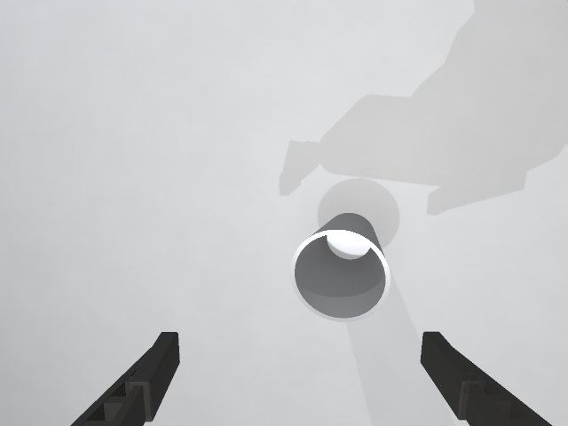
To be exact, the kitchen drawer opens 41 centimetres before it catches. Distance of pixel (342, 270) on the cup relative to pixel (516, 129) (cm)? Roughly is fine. About 17 centimetres.
